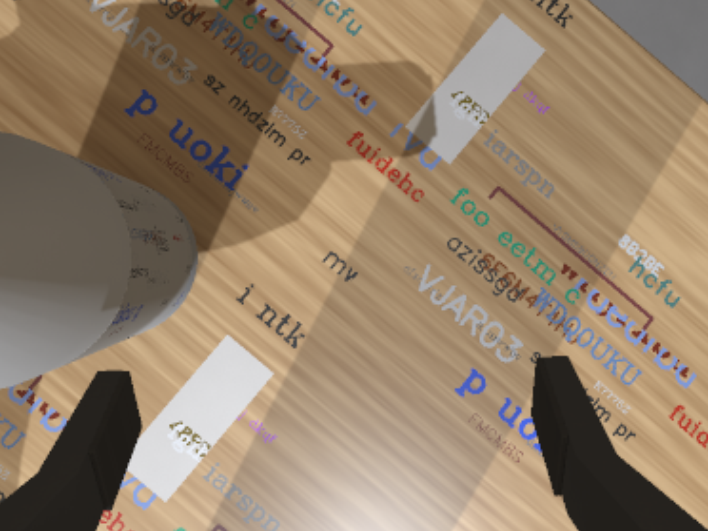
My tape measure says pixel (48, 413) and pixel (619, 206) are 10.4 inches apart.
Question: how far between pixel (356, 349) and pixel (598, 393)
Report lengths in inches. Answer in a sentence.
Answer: It comes to 4.3 inches.

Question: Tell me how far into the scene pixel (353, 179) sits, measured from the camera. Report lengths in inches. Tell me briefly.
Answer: Depth: 12.6 inches.

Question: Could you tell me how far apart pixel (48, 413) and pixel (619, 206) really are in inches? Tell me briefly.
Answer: 10.4 inches

